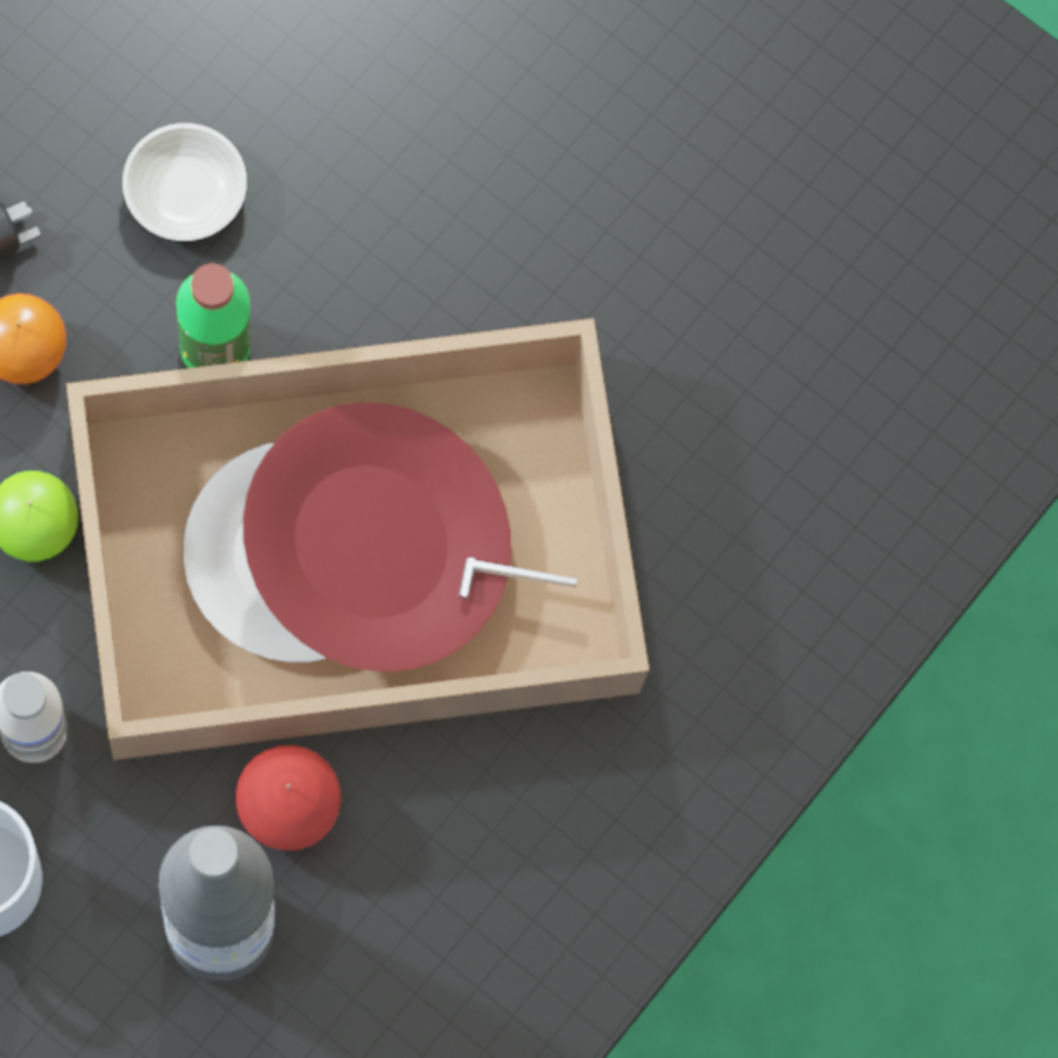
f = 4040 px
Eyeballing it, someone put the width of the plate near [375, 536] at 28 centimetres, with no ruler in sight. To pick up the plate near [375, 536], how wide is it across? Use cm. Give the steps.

Depth ≈ 288.3 cm
Edge pixels: (243, 537), (510, 537)
Size in pixels = 510 − 243 = 267 px
True size = depth × size in pixels ÷ focal length = 288.3 × 267 ÷ 4040 = 19.1 cm
